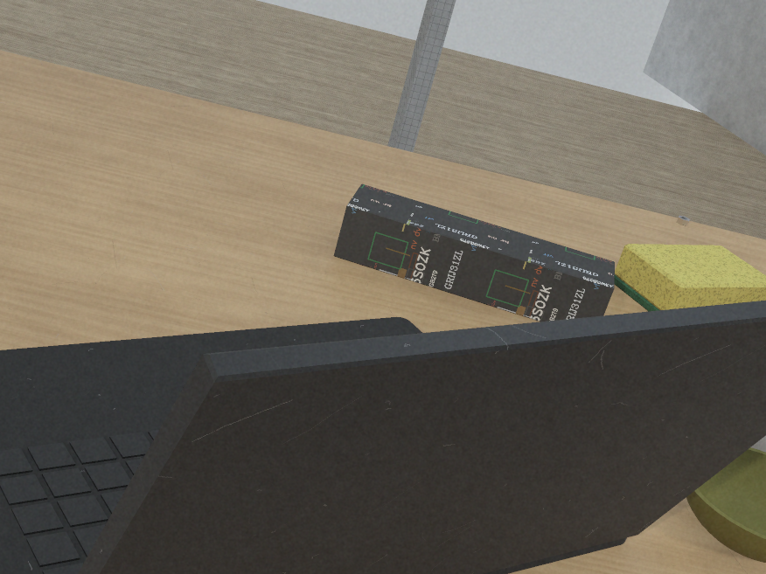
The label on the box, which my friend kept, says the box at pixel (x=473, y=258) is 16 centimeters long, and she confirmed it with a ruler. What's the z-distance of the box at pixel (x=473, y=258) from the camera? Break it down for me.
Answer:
Physical size = 16.0 cm (your figure)
Edges: (343, 219), (609, 301)
Apparent size = sqrt((609 - 343)**2 + (301 - 219)**2) = 278 px
Focal length ~ 1130 px
Depth = focal length * physical size / apparent size = 1130 * 16.0 / 278 = 65.0 cm
